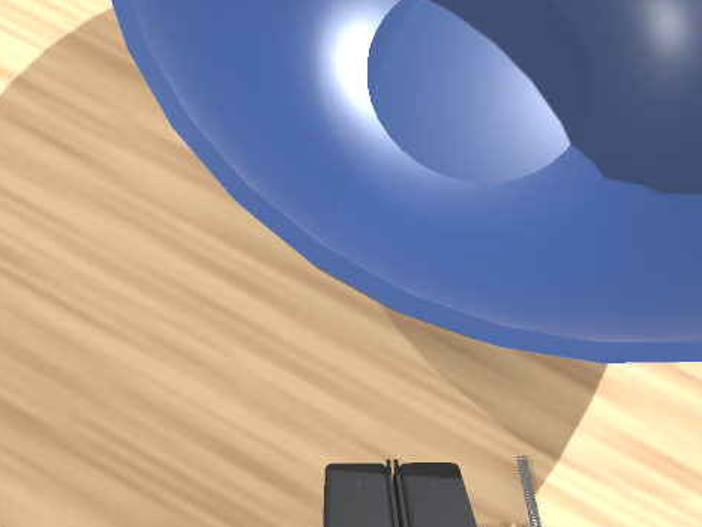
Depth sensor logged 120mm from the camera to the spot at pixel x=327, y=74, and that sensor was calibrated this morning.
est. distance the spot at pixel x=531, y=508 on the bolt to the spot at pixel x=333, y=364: 50mm
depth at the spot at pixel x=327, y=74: 120mm
